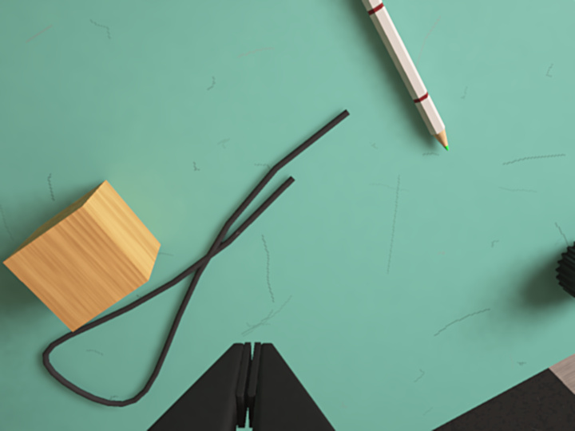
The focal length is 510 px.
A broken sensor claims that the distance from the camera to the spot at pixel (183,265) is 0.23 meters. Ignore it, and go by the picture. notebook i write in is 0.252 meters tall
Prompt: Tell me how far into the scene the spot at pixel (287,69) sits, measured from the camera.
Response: 0.221 meters

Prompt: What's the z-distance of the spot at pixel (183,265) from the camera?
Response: 0.245 meters

